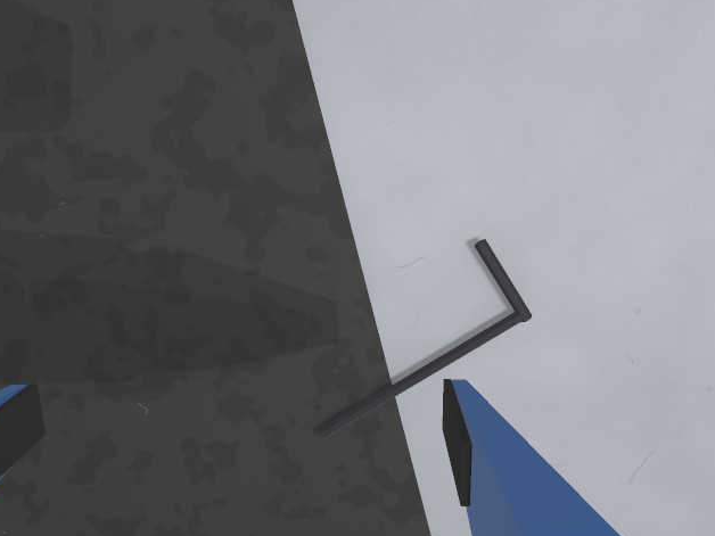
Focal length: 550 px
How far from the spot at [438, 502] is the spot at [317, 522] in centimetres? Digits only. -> 4.3
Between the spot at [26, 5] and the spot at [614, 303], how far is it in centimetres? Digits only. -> 19.3
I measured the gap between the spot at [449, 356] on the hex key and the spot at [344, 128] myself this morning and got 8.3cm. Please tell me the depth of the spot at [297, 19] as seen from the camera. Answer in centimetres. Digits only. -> 16.7
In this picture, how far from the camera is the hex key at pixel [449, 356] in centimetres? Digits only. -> 18.7
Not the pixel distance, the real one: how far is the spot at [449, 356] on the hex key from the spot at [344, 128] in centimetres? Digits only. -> 8.3
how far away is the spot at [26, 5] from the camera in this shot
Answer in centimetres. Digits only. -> 16.8
